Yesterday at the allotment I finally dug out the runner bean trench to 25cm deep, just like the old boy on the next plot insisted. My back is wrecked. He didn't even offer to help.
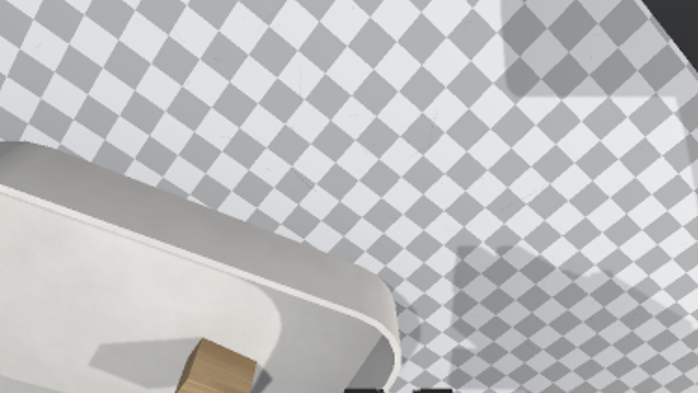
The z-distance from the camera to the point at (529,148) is 21cm.
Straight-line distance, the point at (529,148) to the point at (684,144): 7cm.
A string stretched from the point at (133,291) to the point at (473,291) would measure 18cm.
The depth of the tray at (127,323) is 26cm.
